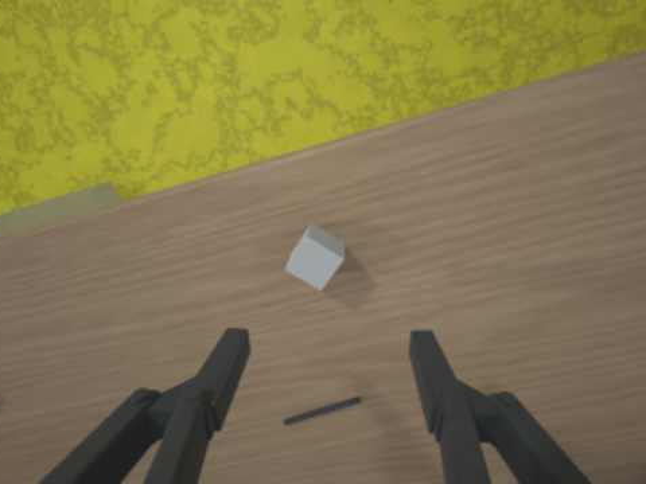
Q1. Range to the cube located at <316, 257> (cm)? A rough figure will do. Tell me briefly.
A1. Somewhere near 17 cm.

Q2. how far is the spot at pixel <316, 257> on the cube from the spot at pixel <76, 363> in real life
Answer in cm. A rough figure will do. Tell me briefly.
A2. My estimate is 18 cm.

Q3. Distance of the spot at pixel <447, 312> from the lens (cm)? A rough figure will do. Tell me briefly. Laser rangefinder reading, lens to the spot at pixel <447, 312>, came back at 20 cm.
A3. It's 20 cm away.

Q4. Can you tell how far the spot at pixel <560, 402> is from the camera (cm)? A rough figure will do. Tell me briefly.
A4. That's 22 cm.

